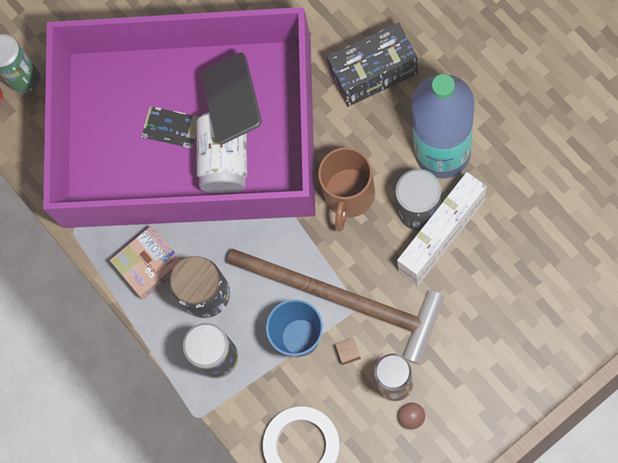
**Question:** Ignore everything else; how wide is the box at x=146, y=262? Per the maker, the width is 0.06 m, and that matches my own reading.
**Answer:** 0.06 m

